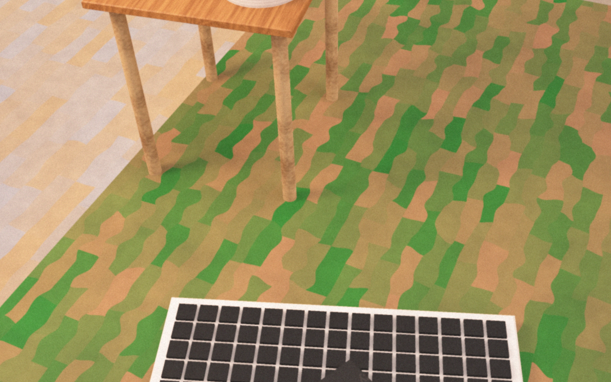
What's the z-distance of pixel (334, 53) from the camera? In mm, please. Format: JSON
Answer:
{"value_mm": 839}
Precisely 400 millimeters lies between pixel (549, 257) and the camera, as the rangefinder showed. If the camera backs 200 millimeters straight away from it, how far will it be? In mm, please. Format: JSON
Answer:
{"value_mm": 600}
